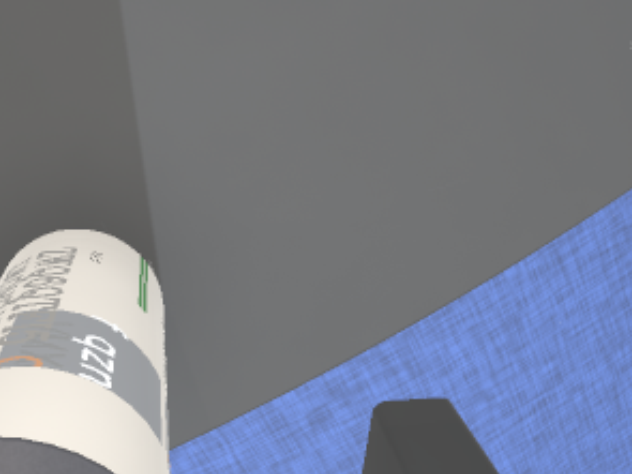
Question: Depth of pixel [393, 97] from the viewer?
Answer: Its depth is about 9.4 in.

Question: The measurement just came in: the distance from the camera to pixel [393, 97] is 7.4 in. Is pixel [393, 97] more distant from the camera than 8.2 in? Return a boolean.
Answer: False

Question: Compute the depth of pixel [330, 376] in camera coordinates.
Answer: Depth: 29.2 in.

